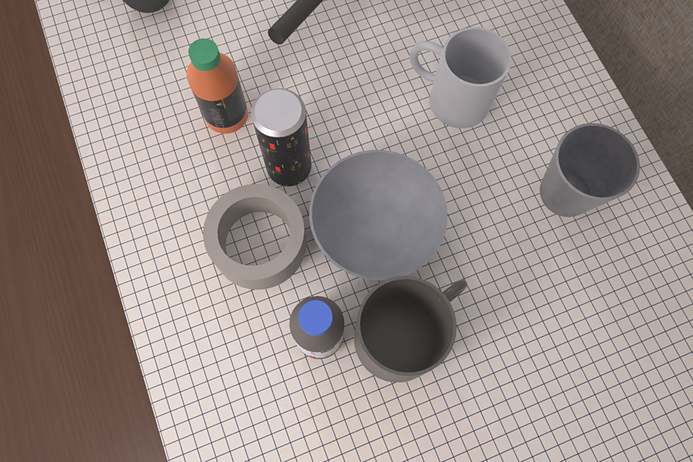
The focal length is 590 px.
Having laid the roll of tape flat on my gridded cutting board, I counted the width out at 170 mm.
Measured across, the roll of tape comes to 170 mm.
